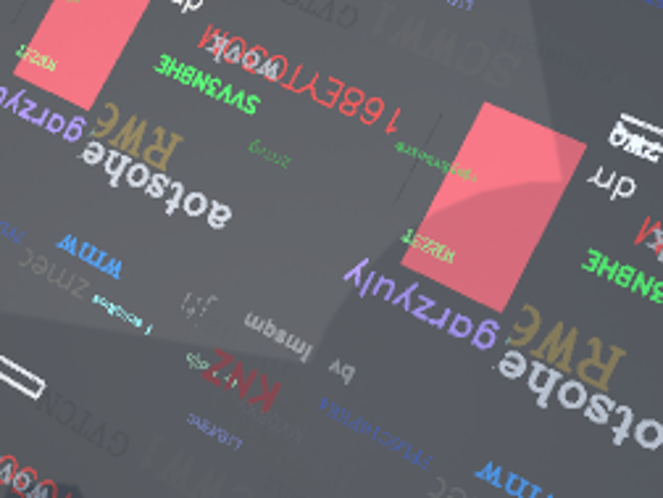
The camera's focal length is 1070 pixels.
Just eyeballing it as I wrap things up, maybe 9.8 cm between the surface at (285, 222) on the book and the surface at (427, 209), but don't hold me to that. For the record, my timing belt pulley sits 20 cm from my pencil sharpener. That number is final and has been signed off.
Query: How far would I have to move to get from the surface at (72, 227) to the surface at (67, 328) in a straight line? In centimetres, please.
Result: 1.3
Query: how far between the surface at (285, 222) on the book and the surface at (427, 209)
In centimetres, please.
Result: 1.7
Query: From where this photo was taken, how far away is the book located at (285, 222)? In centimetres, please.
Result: 13
